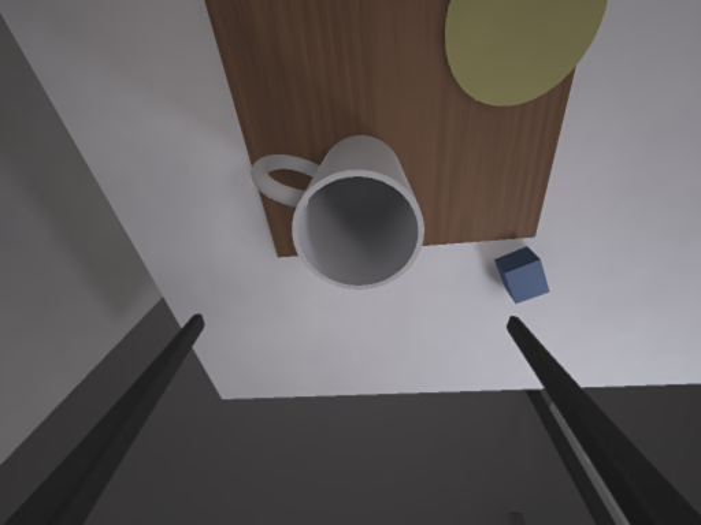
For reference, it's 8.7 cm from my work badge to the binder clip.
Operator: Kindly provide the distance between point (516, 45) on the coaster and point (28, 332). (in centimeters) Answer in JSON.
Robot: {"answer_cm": 69.4}
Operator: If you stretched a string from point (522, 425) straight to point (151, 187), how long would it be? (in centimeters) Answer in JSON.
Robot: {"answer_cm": 208.9}
